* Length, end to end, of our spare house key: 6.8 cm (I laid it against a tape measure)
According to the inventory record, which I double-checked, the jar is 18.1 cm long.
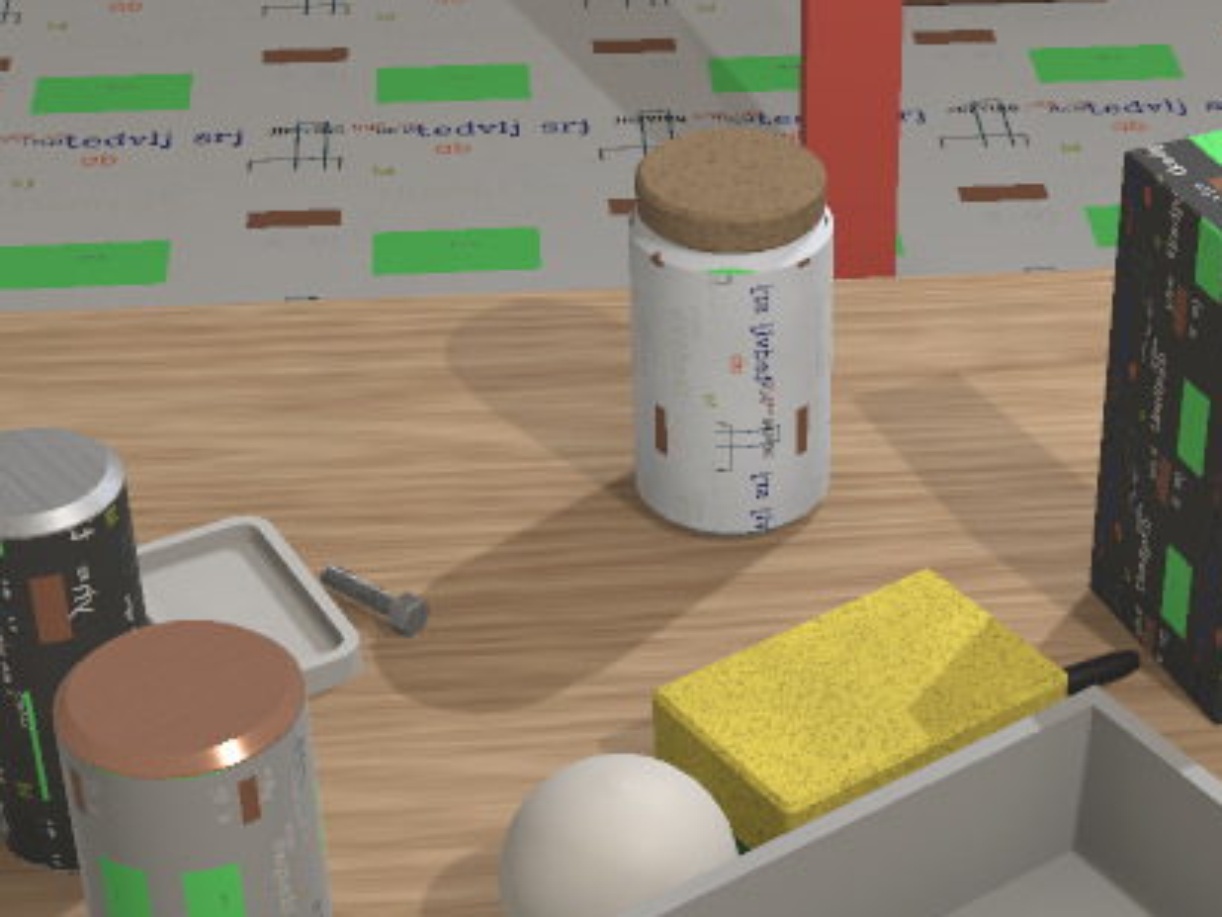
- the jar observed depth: 128.5 cm
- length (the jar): 18.1 cm
